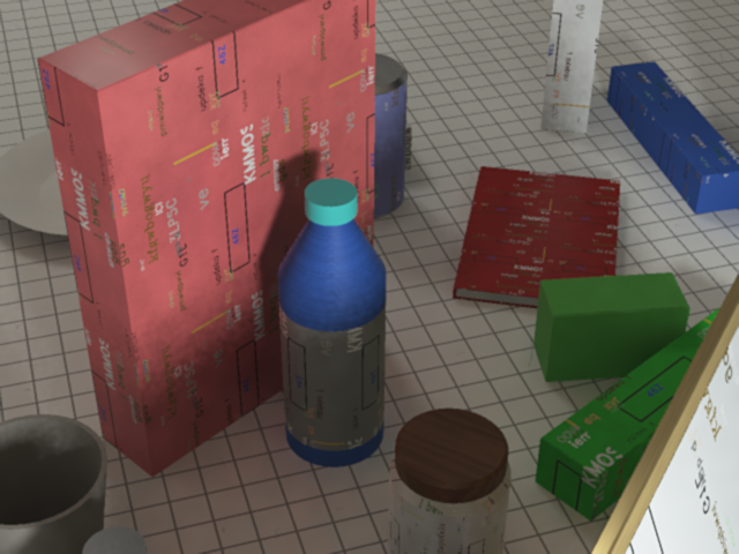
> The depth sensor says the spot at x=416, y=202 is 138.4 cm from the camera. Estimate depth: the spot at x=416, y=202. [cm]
The depth is 138.4 cm.
